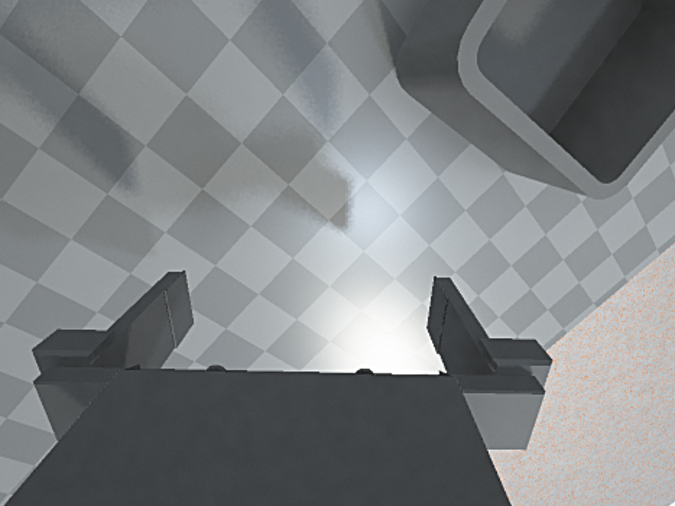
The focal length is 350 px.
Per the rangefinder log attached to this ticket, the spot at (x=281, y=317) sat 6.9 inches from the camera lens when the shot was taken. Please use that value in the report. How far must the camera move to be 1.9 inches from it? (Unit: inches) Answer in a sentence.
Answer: Going by the figure you gave, it's 5 inches.
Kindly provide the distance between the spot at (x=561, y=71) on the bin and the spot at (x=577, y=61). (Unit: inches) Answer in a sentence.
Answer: It comes to 0.3 inches.
